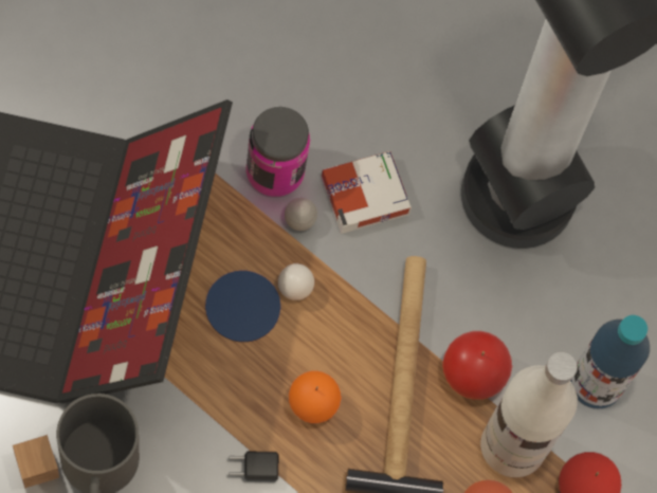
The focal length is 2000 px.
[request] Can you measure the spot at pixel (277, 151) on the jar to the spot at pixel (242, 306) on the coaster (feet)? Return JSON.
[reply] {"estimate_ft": 0.6}
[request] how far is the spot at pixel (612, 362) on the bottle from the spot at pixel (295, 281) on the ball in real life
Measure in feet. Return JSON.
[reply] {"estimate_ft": 1.2}
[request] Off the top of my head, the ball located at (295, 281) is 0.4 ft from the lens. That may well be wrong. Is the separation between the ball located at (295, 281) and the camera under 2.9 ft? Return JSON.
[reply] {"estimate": false}
